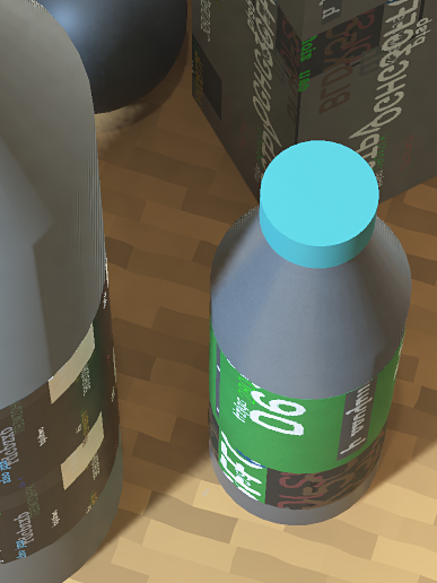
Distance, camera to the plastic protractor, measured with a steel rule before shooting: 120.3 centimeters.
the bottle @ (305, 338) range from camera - 64.1 centimeters
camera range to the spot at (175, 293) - 79.4 centimeters
